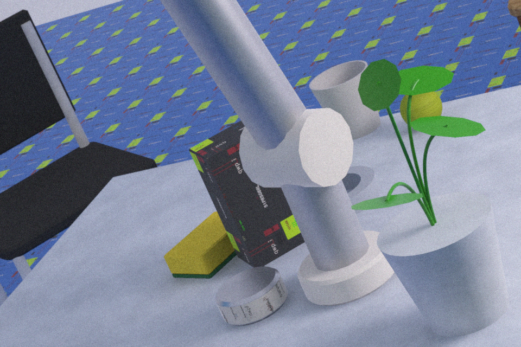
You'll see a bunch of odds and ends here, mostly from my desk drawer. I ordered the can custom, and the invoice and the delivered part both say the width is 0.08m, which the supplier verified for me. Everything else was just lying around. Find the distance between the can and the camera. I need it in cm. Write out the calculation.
Actual size ≈ 8.0 cm (given)
Opposite edges: (219, 311), (283, 281)
Size in the image = √((283 − 219)² + (311 − 281)²) = 71 px
Focal length ≈ 1510 px
Depth = focal length × actual size ÷ size in the image = 1510 × 8.0 ÷ 71 = 170.1 cm
